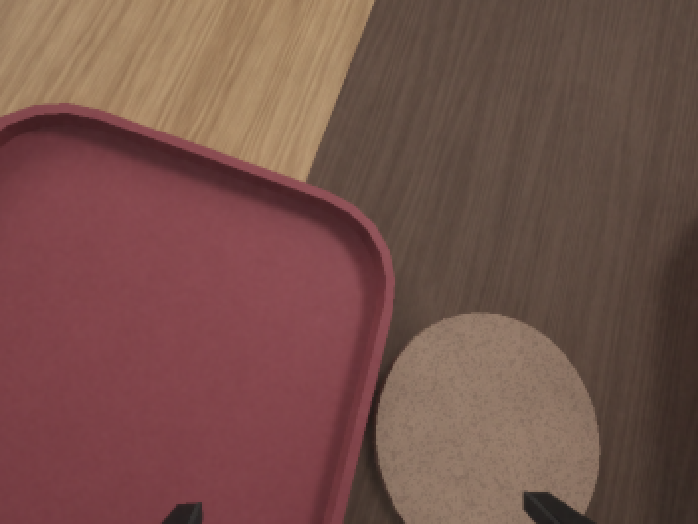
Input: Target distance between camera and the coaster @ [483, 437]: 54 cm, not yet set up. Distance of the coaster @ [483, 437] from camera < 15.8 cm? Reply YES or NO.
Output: NO
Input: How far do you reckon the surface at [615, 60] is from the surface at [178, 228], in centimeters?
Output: approximately 23.3 cm
